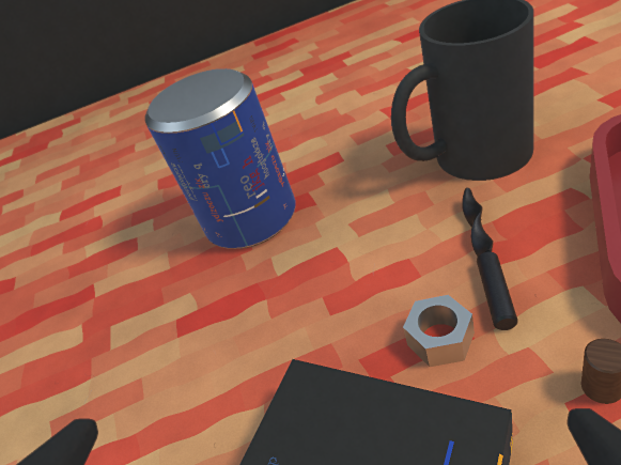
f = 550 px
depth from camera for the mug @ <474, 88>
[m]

~0.339 metres

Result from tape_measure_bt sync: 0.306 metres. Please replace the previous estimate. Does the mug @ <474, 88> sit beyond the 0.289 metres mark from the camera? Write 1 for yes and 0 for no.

1

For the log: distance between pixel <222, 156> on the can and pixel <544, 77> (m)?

~0.265 metres

